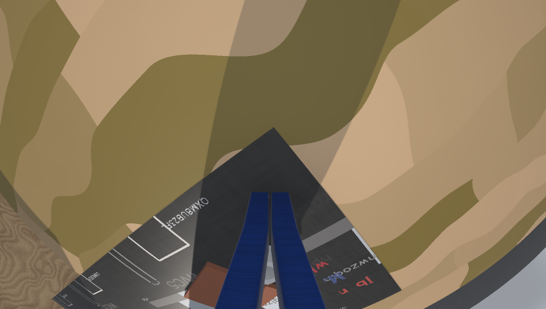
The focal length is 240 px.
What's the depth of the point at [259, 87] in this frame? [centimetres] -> 9.9
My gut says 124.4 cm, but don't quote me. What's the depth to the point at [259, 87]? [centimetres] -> 9.9
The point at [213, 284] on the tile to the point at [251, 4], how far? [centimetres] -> 18.1
